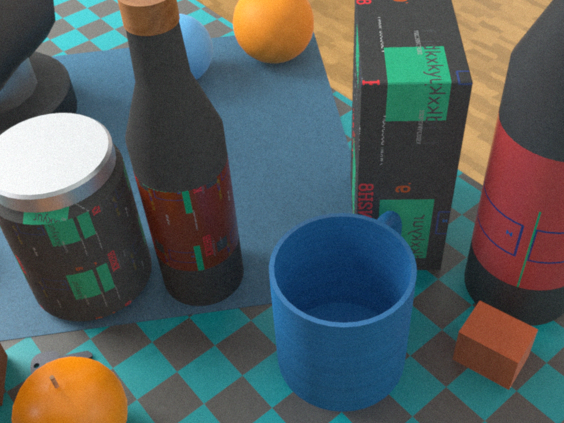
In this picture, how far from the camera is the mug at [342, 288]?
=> roughly 49.1cm
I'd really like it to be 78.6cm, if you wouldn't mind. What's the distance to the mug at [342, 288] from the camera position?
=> roughly 49.1cm
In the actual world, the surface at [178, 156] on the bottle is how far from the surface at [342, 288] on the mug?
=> roughly 15.6cm
